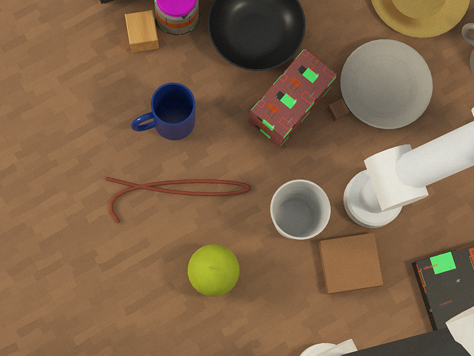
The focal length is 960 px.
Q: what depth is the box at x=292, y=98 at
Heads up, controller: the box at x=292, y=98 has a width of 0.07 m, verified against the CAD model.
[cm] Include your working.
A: True span = 7.0 cm (as stated)
Edges: (274, 83), (309, 112)
Apparent span = √((309 − 274)² + (112 − 83)²) = 45 px
Depth = focal length × true span ÷ apparent span = 960 × 7.0 ÷ 45 = 149.3 cm
